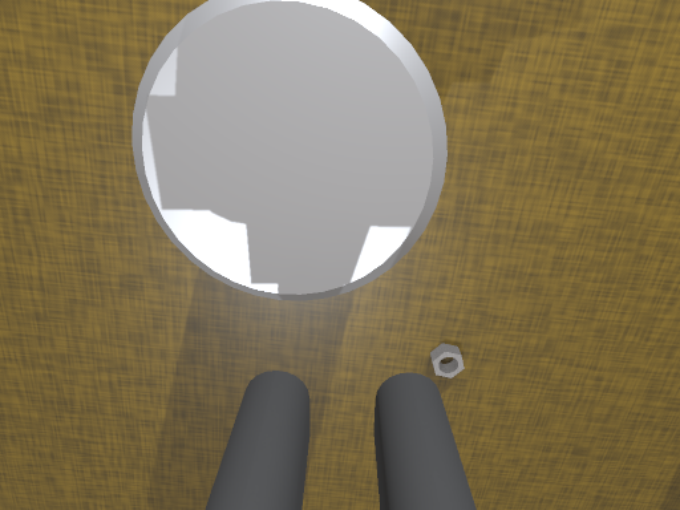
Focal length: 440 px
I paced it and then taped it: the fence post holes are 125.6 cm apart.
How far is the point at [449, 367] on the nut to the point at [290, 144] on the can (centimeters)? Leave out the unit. 19
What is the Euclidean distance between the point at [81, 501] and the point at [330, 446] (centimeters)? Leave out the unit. 17.8
